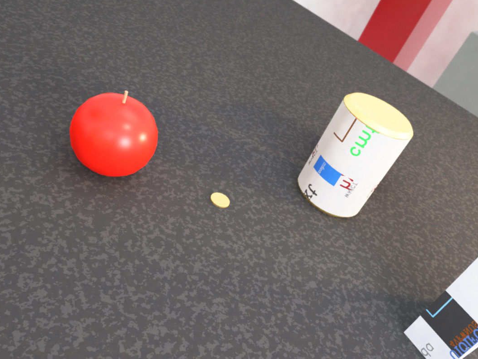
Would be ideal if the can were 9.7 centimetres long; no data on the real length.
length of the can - 12.5 centimetres
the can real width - 7.1 centimetres
